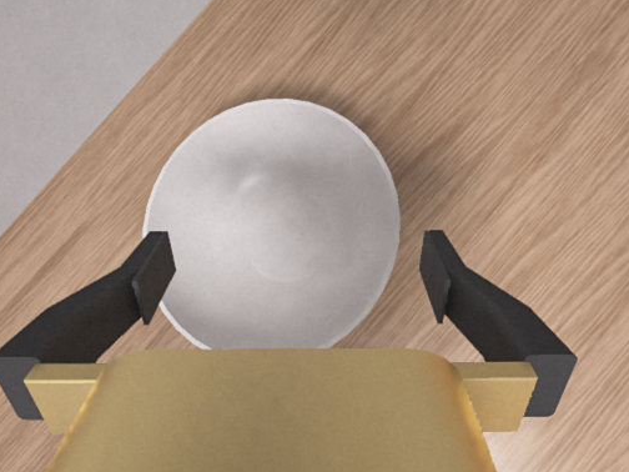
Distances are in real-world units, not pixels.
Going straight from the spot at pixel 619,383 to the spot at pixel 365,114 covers 0.254 m.
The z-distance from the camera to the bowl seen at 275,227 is 0.326 m.
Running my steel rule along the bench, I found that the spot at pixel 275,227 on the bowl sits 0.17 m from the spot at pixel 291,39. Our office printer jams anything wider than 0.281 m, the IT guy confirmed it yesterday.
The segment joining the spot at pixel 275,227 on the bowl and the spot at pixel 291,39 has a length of 0.17 m.
